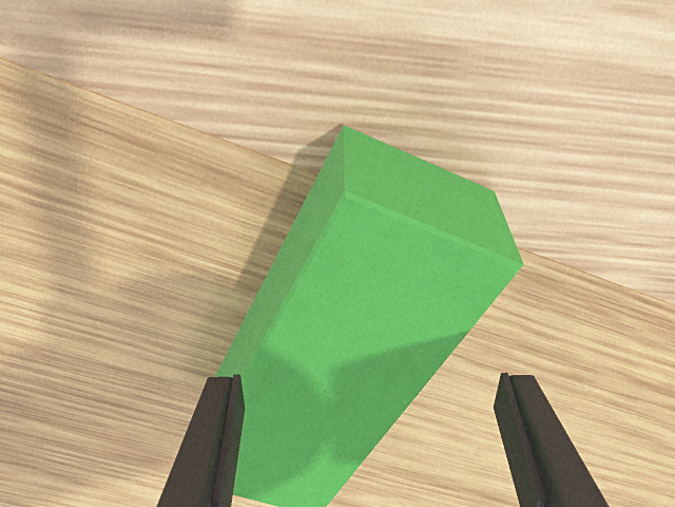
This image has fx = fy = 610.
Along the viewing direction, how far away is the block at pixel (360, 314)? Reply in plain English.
I'd estimate 6.2 inches.

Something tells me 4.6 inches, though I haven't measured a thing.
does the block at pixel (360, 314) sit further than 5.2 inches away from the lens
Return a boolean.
true

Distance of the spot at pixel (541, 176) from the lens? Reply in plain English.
Estimated at 7 inches.

